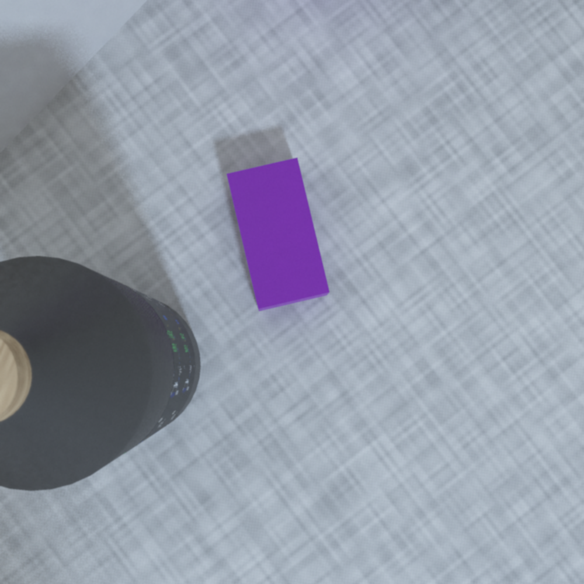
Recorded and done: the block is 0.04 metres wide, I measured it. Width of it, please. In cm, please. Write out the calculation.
Real size: about 4.0 cm (given)
Answer: 4.0 cm
